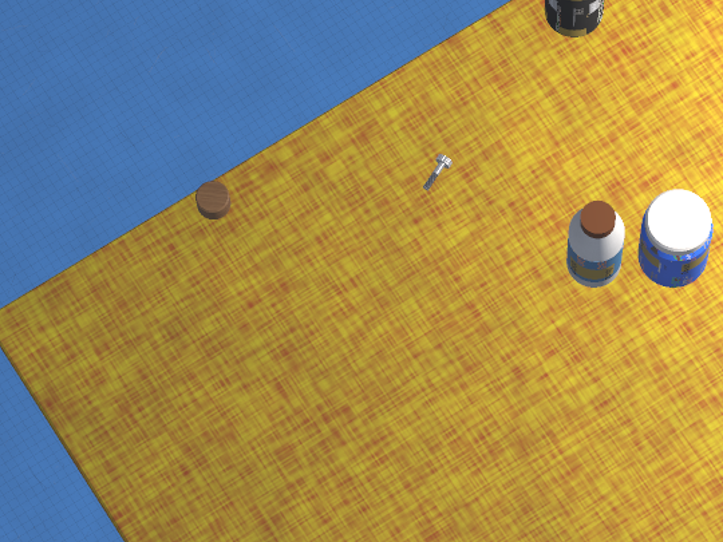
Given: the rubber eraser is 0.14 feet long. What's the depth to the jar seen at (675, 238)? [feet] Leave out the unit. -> 9.6
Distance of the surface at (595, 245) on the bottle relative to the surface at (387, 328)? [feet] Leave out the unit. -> 0.7
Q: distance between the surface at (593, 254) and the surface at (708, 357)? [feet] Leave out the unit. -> 0.5
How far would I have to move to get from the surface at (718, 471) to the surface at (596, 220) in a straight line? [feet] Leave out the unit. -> 0.8
